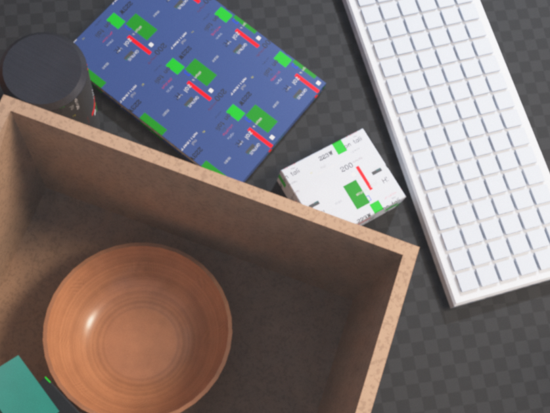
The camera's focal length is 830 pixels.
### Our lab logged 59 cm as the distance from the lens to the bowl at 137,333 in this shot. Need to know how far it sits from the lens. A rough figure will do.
59 cm.

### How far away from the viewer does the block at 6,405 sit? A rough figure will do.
Approximately 45 cm.

